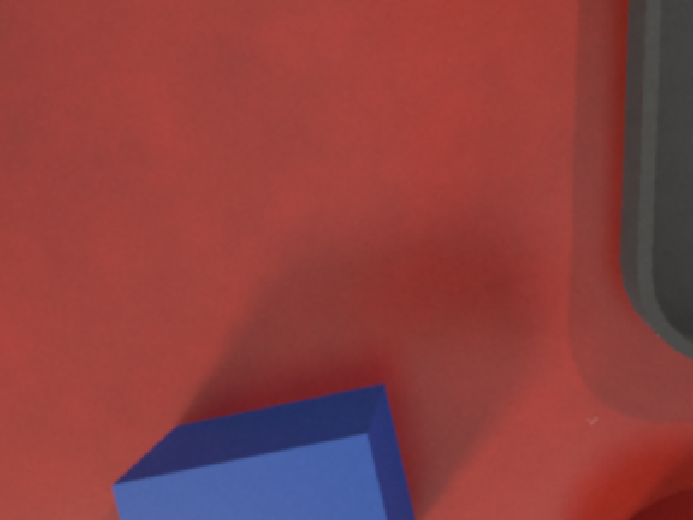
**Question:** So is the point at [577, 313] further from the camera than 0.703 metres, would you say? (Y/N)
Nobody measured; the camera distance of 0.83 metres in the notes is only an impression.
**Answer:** N

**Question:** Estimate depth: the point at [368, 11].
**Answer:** 0.259 metres

